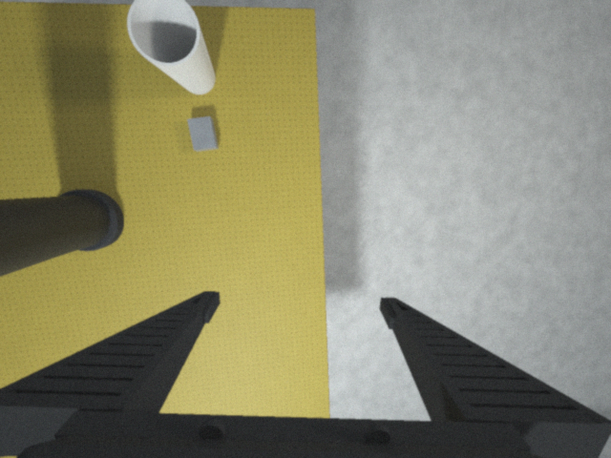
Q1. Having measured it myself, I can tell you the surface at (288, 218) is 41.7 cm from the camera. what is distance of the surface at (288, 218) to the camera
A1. 41.7 cm

